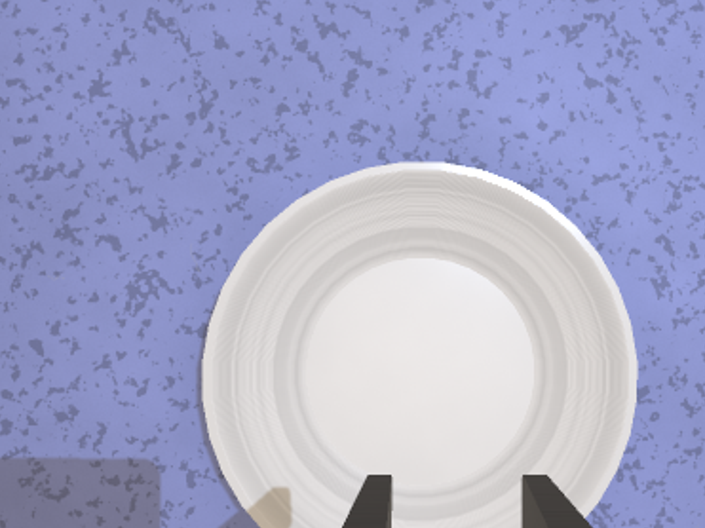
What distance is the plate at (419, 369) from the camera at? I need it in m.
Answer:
about 0.278 m
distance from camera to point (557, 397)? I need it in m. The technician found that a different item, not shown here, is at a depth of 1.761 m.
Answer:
about 0.269 m
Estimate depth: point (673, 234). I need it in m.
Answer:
about 0.275 m
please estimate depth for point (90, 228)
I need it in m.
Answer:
about 0.291 m
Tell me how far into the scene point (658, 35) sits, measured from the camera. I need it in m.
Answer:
about 0.275 m
